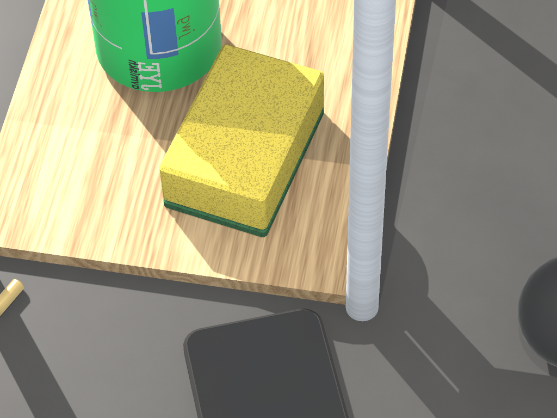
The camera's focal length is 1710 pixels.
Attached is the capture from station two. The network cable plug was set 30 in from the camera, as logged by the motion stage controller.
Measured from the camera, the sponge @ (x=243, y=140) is 35 in away.
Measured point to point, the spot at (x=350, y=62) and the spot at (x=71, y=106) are 6 in apart.
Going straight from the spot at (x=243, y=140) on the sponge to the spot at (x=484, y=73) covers 6 in.
